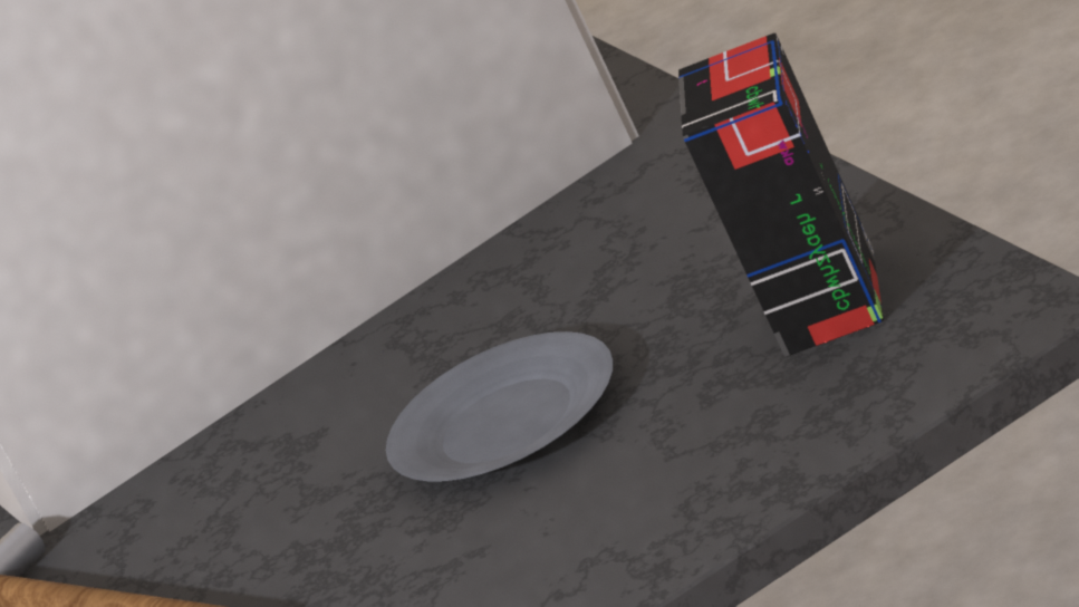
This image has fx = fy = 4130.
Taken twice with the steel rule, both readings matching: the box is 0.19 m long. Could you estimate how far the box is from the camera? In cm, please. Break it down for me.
True size ≈ 19.0 cm (your figure)
Opposite edges: (716, 55), (842, 336)
Apparent size = sqrt((842 - 716)^2 + (336 - 55)^2) = 308 px
Depth = focal length * true size / apparent size = 4130 * 19.0 / 308 = 254.8 cm
